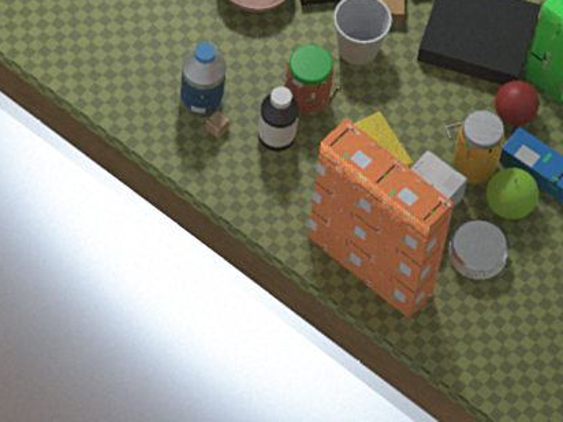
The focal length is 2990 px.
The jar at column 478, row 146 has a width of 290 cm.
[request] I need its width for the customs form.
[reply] I think there's been a mix-up: it looks like 6 cm, not 290 cm.
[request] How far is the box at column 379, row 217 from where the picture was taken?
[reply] 417 cm.
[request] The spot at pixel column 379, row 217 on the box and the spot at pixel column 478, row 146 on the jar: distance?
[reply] 25 cm.
